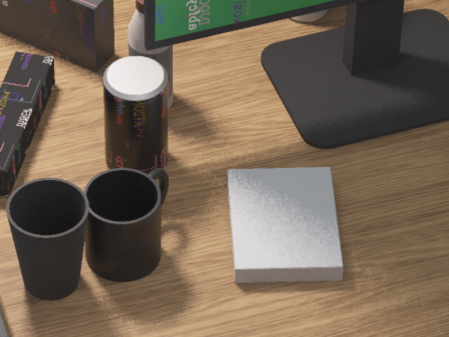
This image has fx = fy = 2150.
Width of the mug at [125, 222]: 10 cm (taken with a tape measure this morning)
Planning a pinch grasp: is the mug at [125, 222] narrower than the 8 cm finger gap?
No.

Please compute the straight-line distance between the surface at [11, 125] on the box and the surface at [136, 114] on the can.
~21 cm.

